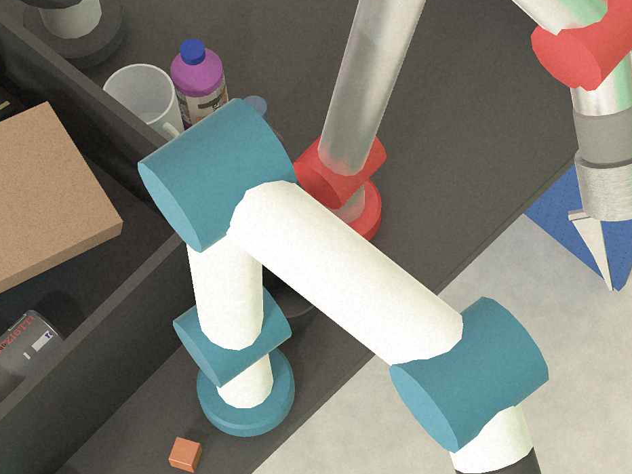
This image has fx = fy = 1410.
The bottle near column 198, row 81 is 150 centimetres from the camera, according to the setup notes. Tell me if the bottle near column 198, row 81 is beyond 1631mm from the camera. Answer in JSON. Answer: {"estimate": false}
